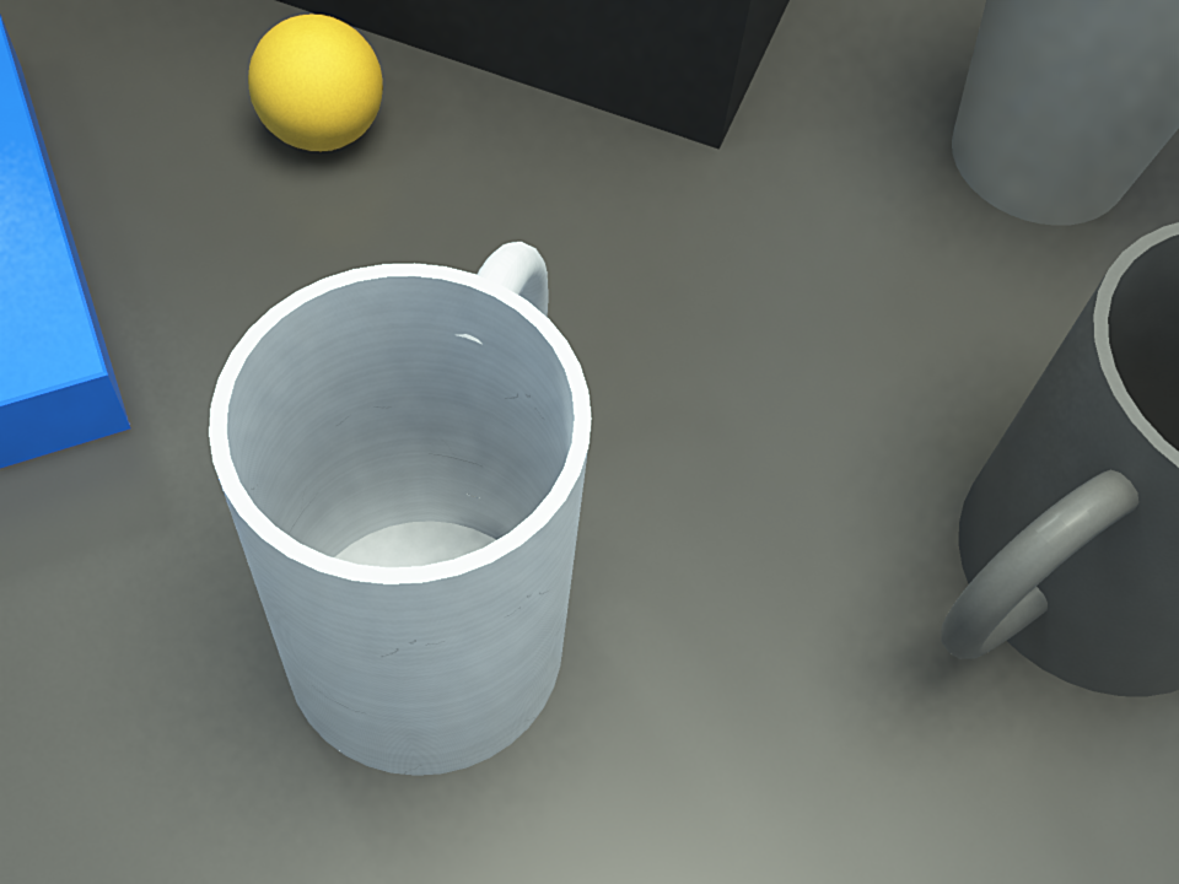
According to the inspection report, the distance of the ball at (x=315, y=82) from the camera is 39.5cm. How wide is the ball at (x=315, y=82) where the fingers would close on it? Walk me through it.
Depth ≈ 39.5 cm, as given
Edges: (248, 82), (382, 82)
Size in pixels = 382 - 248 = 134 px
Focal length ≈ 1340 px
Real size = depth * size in pixels / focal length = 39.5 * 134 / 1340 = 4.0 cm
